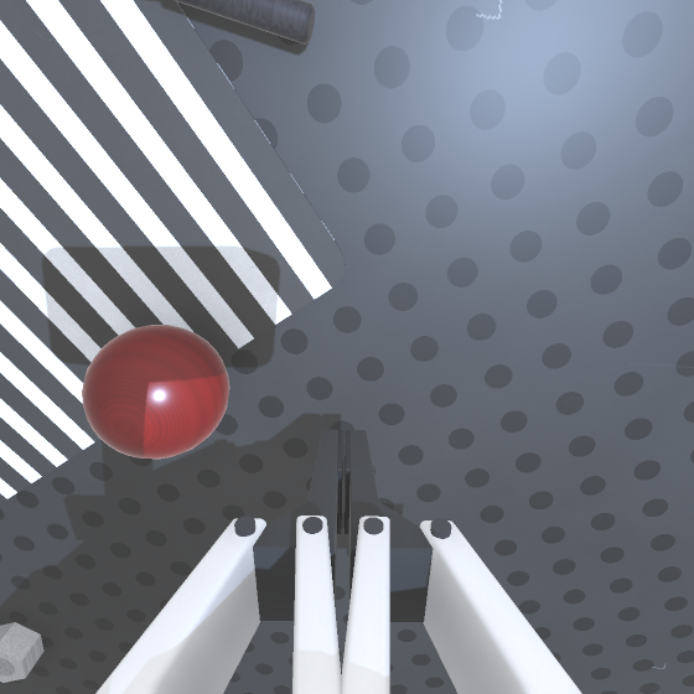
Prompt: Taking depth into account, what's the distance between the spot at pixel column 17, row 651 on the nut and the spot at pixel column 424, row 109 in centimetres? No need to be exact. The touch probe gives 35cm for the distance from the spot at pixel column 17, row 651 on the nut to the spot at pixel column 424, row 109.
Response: 35cm.

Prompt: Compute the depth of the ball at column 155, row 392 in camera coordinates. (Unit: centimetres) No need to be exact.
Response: 13cm.

